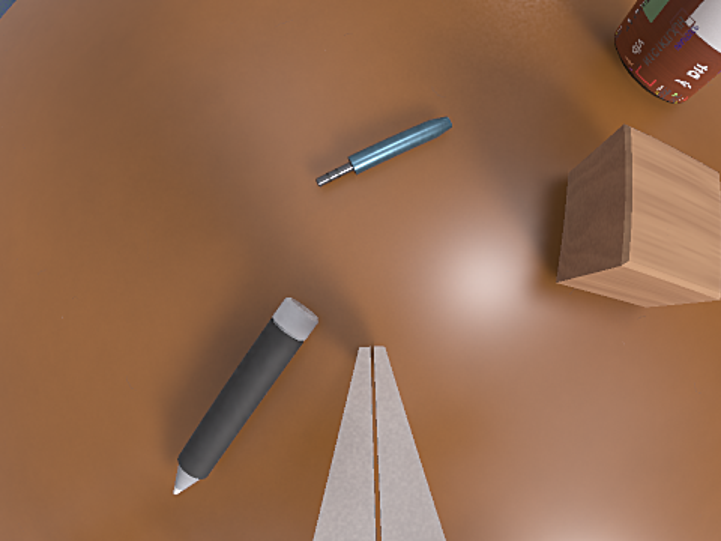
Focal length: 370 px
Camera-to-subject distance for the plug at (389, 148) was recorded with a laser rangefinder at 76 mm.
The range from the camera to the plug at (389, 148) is 76 mm.
